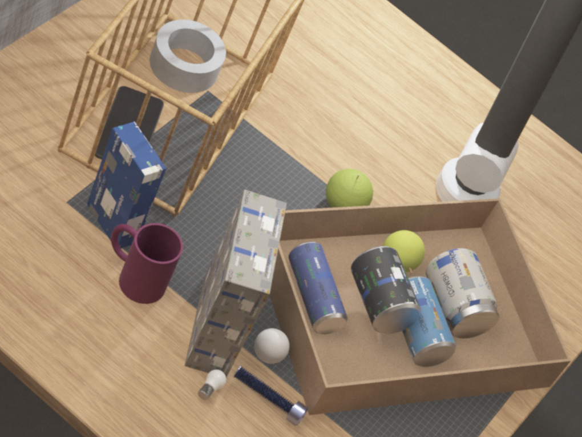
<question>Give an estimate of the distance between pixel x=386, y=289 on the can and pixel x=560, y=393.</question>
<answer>1.06 m</answer>
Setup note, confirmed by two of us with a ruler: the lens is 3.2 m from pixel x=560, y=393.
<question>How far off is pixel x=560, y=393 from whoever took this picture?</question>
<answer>3.2 m</answer>
